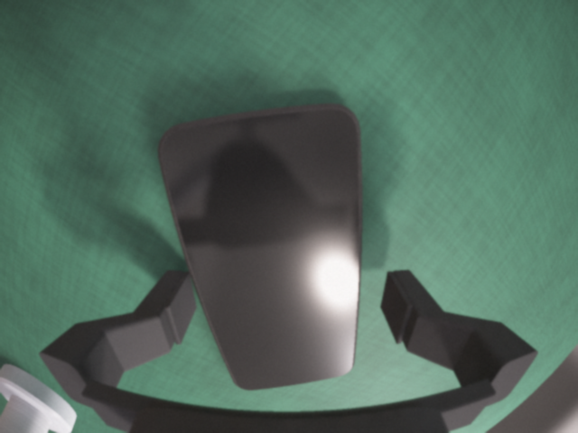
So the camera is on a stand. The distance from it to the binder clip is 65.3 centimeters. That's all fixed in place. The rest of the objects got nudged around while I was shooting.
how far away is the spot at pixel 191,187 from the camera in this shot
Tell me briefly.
8.6 centimeters or so.
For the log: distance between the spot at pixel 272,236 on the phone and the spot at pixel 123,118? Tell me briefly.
Roughly 7 centimeters.
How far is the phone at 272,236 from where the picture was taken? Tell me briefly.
Maybe 9.7 centimeters.
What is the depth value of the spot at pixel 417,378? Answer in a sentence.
The spot at pixel 417,378 sits about 16.8 centimeters away.
